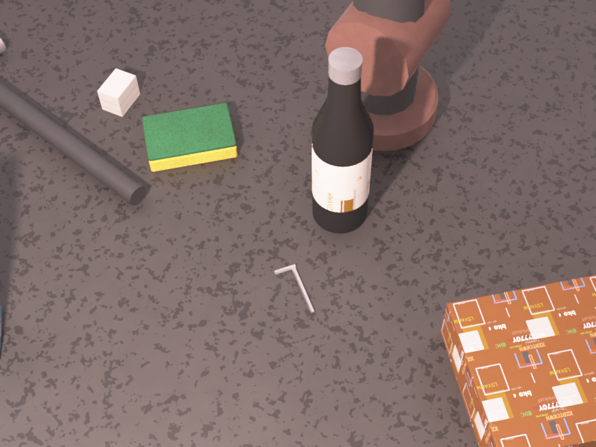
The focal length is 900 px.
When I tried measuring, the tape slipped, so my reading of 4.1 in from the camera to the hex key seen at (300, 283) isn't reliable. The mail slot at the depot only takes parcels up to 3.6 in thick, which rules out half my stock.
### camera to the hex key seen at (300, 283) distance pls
36.6 in

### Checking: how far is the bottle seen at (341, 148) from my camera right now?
33.6 in

